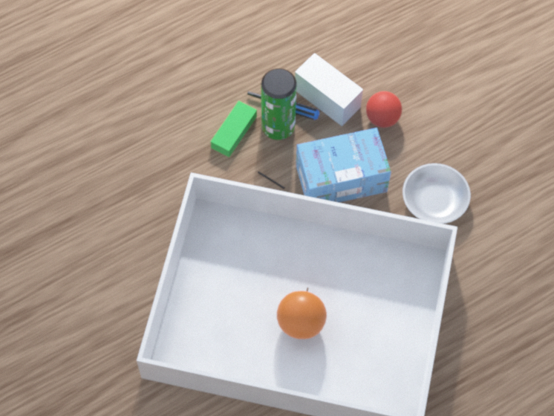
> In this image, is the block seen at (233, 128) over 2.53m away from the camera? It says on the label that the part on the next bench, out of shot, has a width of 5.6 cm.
no
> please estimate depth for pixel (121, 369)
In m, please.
1.82m
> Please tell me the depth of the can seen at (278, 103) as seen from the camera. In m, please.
1.89m
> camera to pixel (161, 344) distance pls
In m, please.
1.84m
